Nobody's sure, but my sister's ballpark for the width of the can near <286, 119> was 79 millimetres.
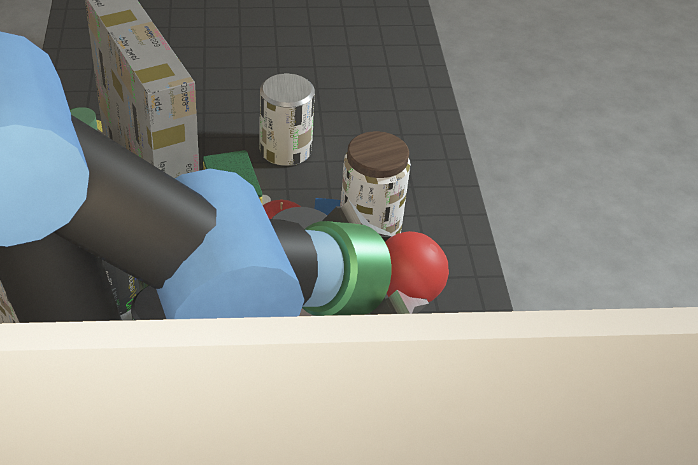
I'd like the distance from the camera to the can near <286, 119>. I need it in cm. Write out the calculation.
Physical size ≈ 7.2 cm
Opposite edges: (260, 119), (313, 119)
Size in the image = 313 − 260 = 53 px
Focal length ≈ 1030 px
Depth = focal length × physical size / size in the image = 1030 × 7.2 / 53 = 139.9 cm
